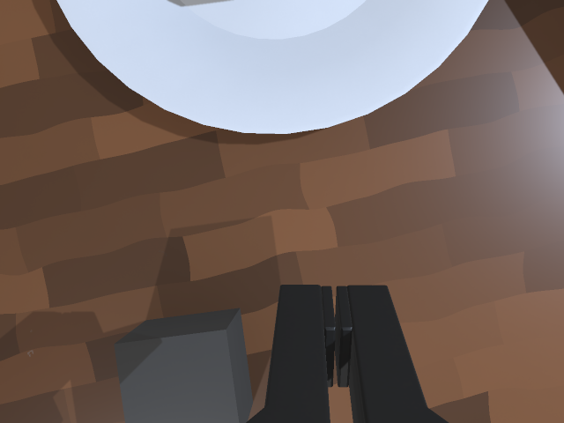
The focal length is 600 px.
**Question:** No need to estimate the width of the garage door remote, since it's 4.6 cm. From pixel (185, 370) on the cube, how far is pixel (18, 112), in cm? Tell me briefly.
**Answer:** Estimated: 15.3 cm.

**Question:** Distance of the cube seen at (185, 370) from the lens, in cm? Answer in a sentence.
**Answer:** The depth is 24.9 cm.

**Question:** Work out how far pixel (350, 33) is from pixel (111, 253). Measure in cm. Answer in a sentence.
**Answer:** My estimate is 15.7 cm.

